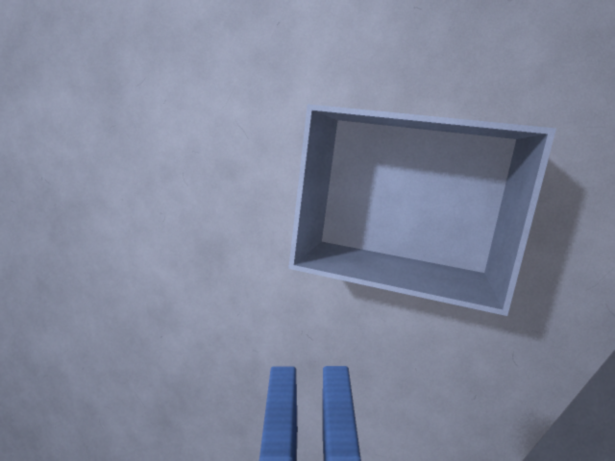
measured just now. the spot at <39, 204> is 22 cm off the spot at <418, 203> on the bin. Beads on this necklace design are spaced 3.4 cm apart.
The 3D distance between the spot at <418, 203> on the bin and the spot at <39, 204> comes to 22 cm.
